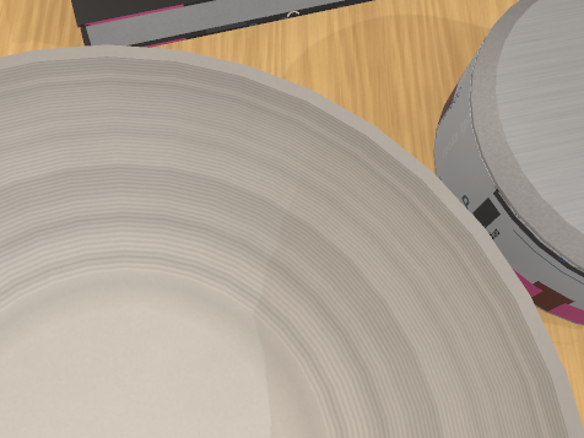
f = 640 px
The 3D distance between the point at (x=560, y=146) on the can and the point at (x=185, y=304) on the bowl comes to 90 millimetres.
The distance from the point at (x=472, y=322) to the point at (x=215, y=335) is 57 millimetres.
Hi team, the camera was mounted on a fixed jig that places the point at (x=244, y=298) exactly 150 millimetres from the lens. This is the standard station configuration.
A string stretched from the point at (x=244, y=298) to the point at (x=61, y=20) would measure 98 millimetres.
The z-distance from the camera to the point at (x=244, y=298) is 150 millimetres.
